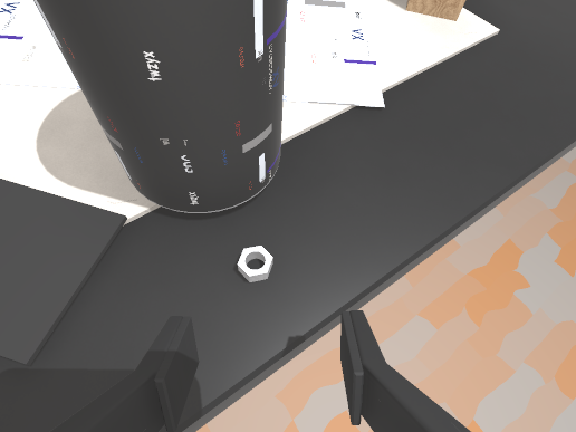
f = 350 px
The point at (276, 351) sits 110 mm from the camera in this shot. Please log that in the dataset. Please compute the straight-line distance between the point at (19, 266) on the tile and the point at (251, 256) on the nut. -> It comes to 74 mm.
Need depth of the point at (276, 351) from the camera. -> The depth is 110 mm.
